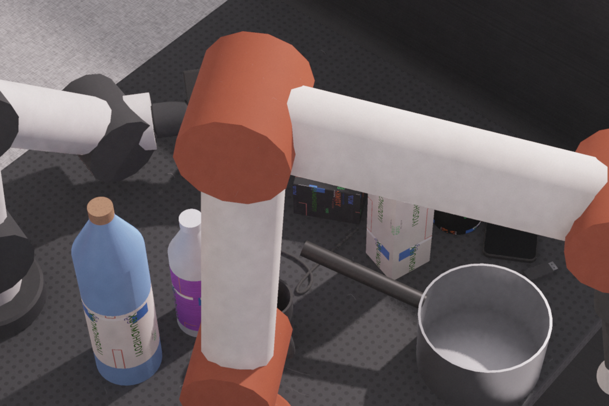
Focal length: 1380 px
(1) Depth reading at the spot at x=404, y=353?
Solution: 1.83 m
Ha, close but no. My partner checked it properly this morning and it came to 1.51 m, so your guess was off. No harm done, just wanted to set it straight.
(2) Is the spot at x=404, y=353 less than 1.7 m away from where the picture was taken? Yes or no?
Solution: yes
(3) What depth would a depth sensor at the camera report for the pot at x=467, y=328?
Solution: 1.53 m
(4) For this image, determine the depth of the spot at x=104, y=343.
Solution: 1.43 m
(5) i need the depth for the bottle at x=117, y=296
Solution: 1.37 m
